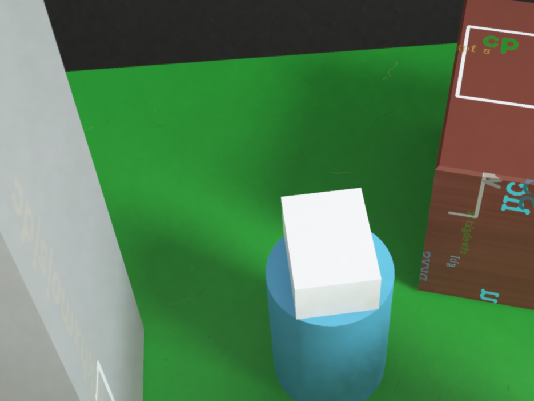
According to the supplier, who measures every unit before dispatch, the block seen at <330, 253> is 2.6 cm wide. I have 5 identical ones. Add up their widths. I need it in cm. It works out to 13 cm.
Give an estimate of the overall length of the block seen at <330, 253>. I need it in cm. 3.8 cm.
